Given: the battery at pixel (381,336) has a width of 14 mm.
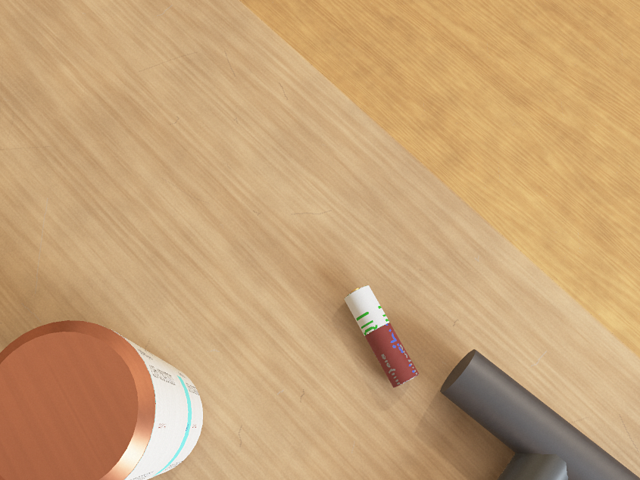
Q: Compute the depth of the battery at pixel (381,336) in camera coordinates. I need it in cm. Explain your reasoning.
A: Physical span ≈ 1.4 cm (as stated)
Edges: (368, 342), (392, 328)
Span in the image = √((392 - 368)² + (342 - 328)²) = 28 px
Focal length ≈ 620 px
Depth = focal length · physical span / span in the image = 620 · 1.4 / 28 = 31.0 cm
